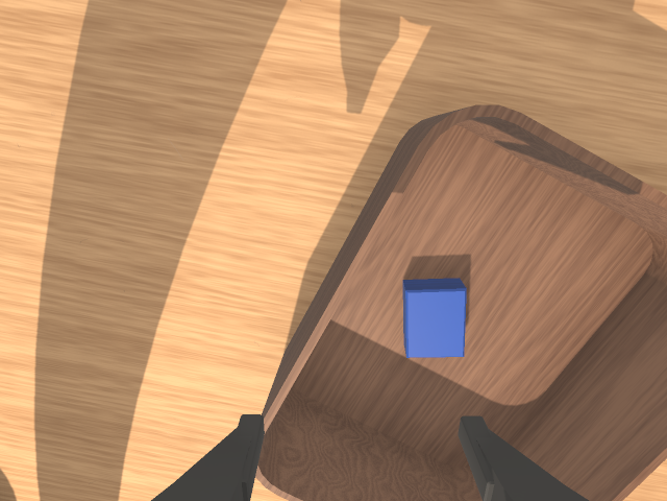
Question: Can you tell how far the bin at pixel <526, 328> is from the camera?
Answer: about 0.232 m

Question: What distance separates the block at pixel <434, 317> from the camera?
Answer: about 0.215 m

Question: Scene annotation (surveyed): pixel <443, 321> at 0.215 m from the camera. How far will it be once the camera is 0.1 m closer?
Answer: 0.115 m

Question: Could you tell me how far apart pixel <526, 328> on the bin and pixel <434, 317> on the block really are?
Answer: about 0.064 m

